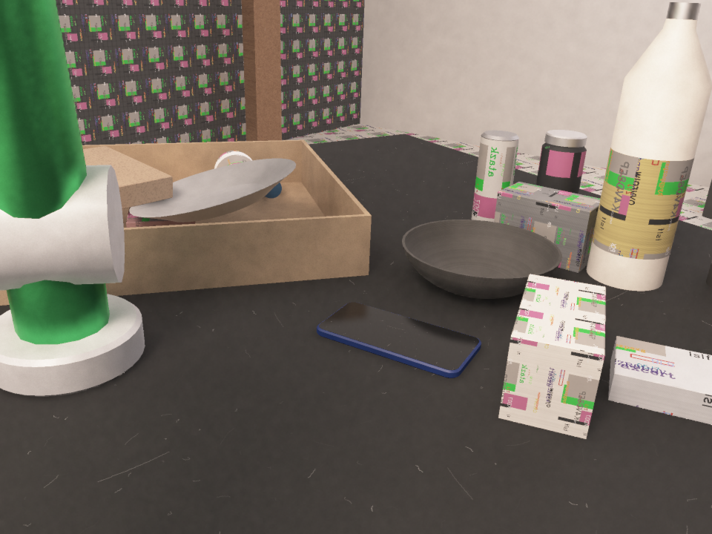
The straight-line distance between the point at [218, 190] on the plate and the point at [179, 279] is 8.4 in.
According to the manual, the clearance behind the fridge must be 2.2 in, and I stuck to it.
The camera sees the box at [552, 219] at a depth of 30.6 in.
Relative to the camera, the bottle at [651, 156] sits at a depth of 26.6 in.
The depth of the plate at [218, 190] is 34.1 in.
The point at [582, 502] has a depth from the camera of 16.7 in.
